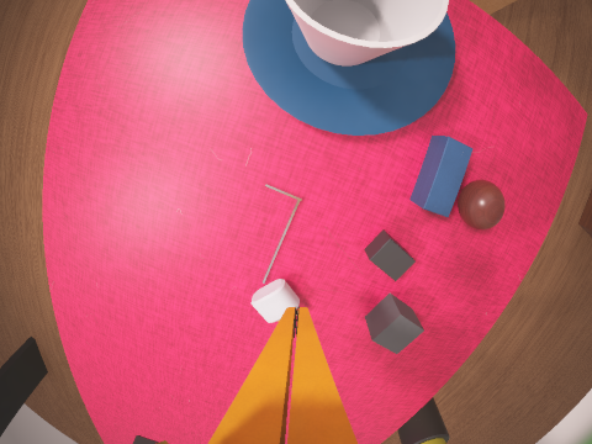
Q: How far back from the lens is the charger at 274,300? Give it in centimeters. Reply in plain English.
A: The charger at 274,300 sits about 21.8 cm away.
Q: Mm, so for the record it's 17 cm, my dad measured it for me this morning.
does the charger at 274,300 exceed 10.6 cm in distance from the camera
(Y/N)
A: Y
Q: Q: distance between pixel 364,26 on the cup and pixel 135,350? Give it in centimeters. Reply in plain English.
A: It comes to 33.2 cm.
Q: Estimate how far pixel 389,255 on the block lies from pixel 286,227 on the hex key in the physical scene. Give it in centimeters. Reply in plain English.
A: 6.7 cm
